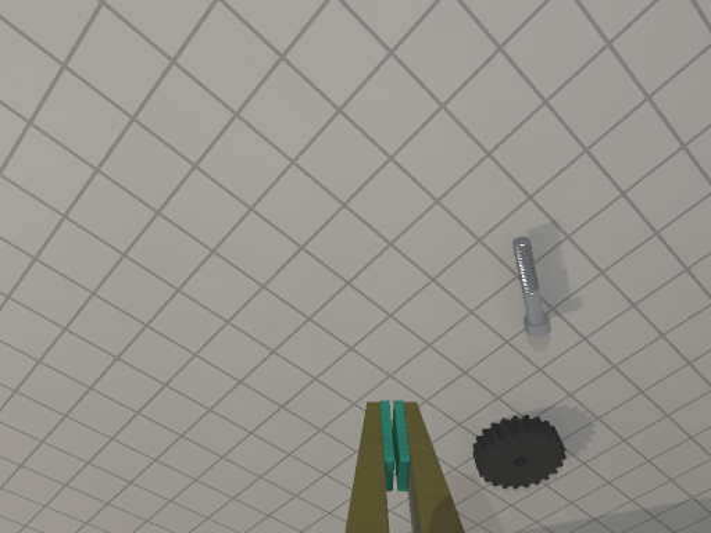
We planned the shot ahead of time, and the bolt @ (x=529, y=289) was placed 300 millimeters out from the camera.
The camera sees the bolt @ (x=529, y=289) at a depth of 300 millimeters.
